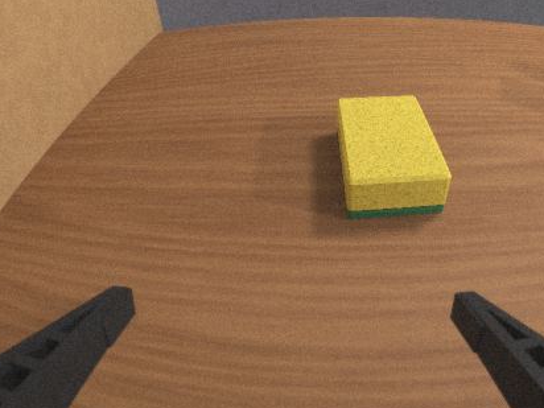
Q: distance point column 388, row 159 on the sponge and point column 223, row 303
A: around 4.6 in
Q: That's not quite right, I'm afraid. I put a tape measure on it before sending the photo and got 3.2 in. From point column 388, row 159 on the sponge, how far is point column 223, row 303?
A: 3.2 in
